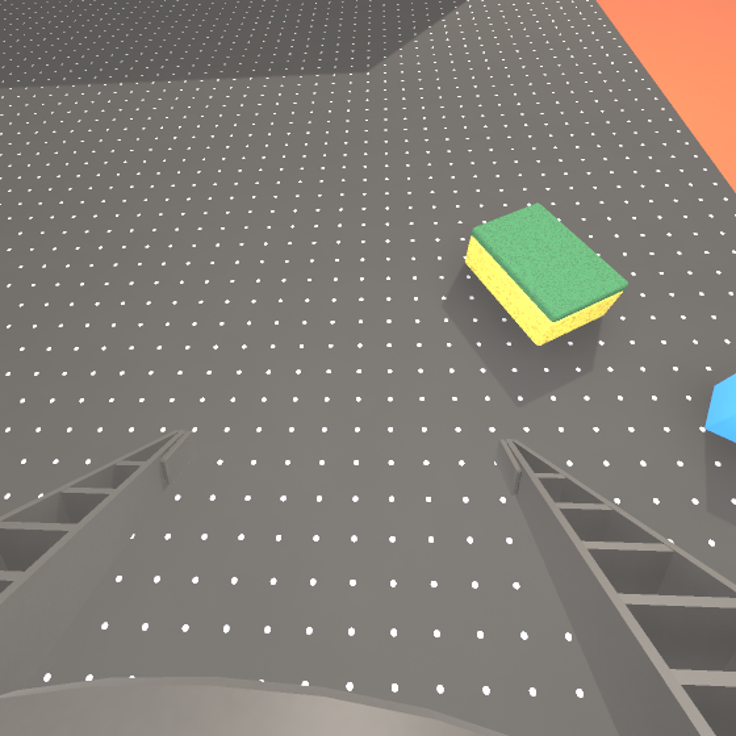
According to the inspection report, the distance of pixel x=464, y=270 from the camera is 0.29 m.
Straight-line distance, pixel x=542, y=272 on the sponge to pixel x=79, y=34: 0.743 m.
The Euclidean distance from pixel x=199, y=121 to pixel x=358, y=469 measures 0.425 m.
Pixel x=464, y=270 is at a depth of 0.29 m.
